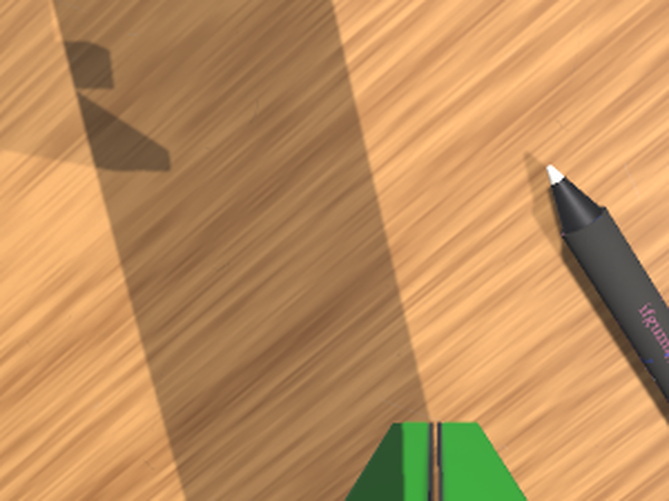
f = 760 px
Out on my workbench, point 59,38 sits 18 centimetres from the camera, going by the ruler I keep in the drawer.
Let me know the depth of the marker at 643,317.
Approx. 16.5 centimetres.
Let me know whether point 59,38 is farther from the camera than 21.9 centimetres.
No.
